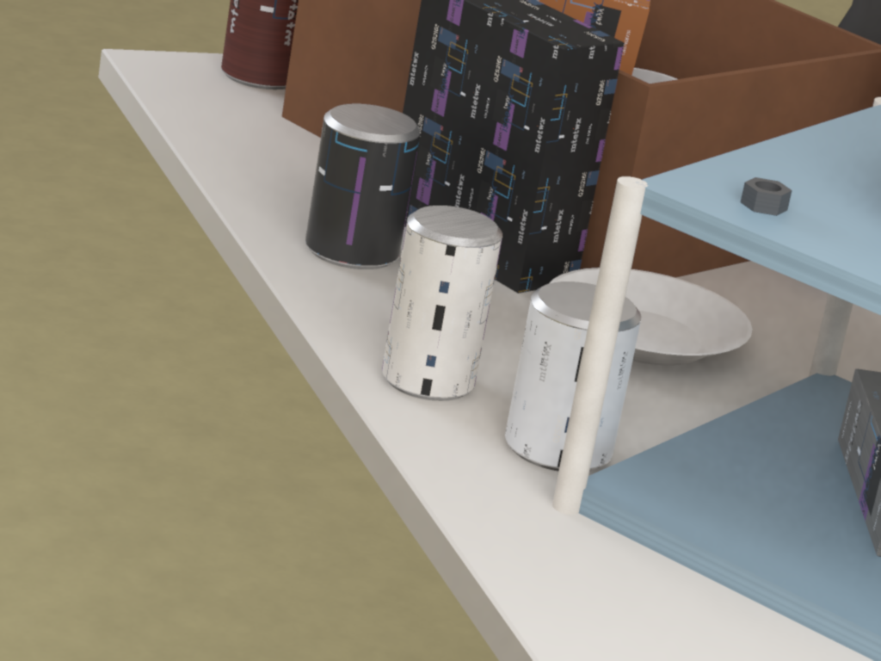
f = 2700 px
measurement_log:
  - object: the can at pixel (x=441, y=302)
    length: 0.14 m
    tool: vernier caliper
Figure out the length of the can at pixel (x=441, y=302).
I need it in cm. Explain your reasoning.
Real span ≈ 14.0 cm (given)
So the length is 14.0 cm.
